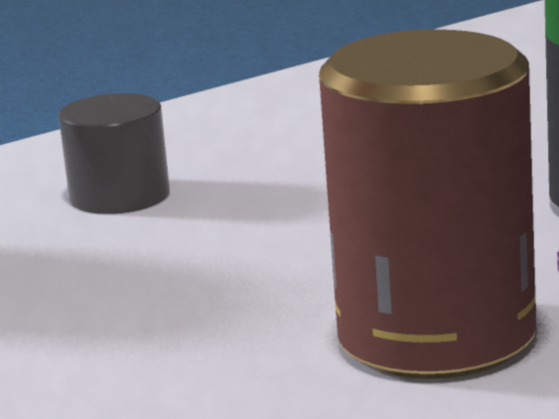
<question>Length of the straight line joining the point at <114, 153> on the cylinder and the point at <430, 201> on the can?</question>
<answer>22.9cm</answer>
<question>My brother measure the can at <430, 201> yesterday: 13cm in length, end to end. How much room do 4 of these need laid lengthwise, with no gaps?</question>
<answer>52cm</answer>
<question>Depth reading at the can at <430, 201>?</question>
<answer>69.1cm</answer>
